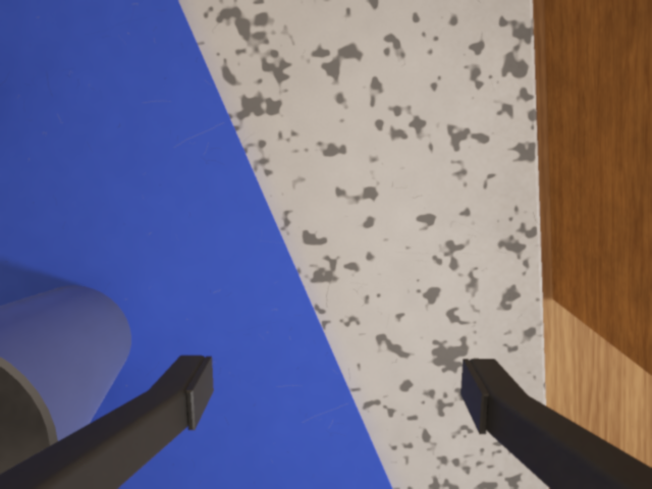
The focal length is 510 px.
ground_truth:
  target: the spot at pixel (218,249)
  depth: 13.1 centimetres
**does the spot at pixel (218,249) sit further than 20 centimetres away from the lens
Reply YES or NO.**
NO.

